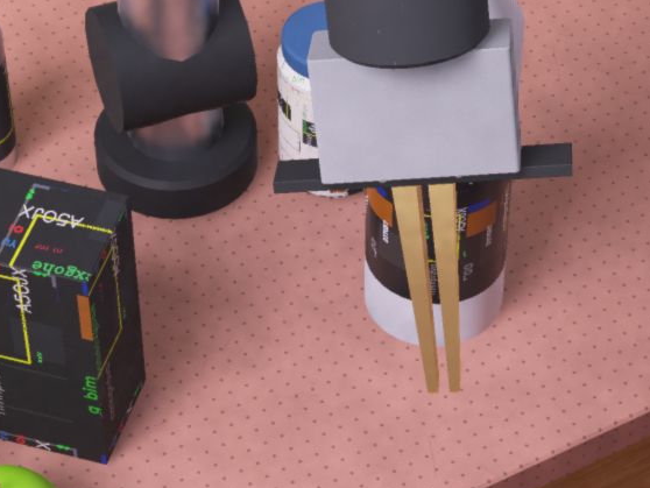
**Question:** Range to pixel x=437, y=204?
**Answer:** The range from the camera to pixel x=437, y=204 is 1079 millimeters.

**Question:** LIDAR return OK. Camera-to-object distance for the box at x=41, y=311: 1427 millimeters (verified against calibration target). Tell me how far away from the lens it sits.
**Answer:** The camera sees the box at x=41, y=311 at a depth of 1427 millimeters.

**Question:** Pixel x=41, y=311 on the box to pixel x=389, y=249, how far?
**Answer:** The direct distance between pixel x=41, y=311 on the box and pixel x=389, y=249 works out to 240 millimeters.

